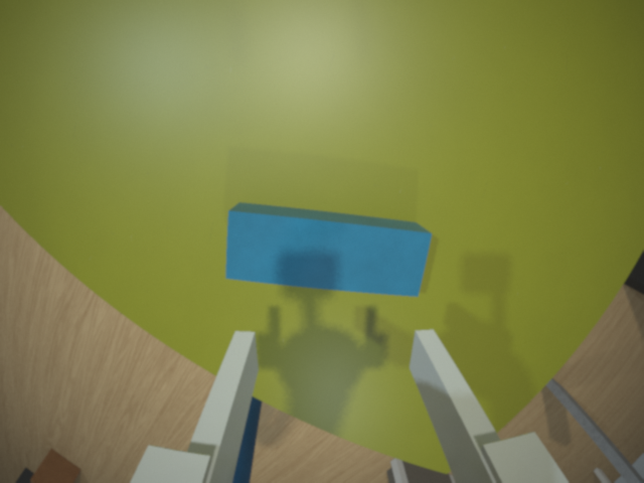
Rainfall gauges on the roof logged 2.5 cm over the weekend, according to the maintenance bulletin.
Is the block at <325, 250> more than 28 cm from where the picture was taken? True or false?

False.

